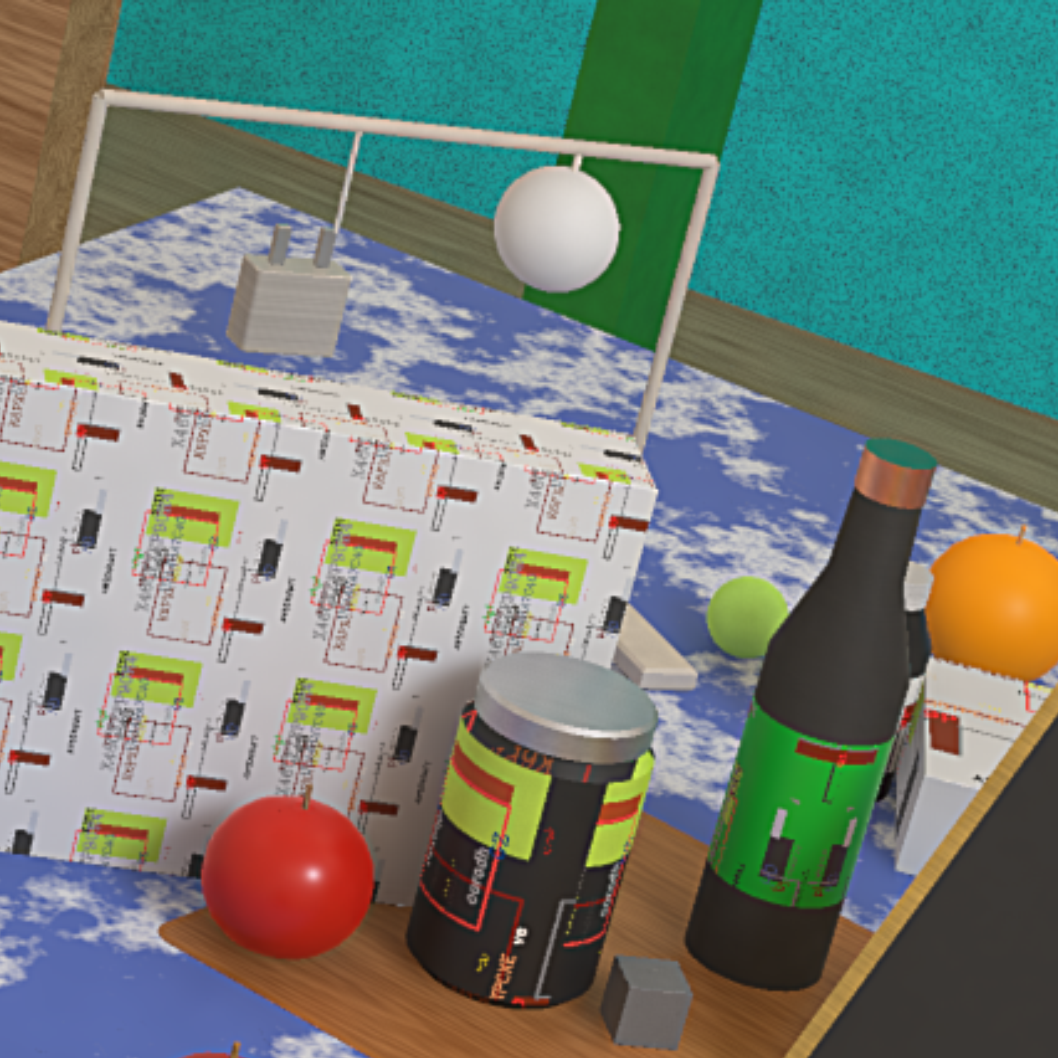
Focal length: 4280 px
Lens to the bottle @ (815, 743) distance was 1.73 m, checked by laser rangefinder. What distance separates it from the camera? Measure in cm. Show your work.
Distance from the camera = 173.0 cm (your figure)
So the depth is 173.0 cm.
